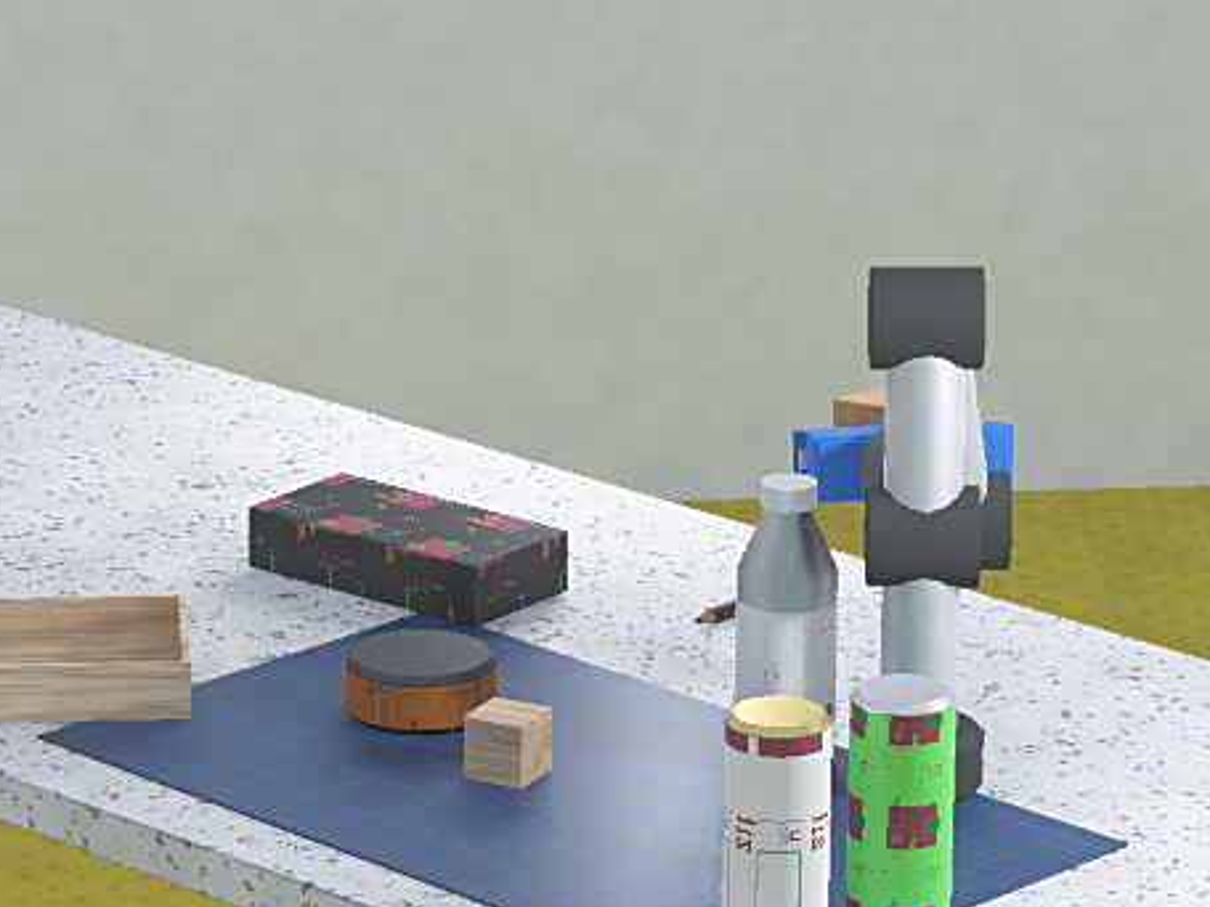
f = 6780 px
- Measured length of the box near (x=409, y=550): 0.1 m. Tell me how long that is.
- 0.1 m
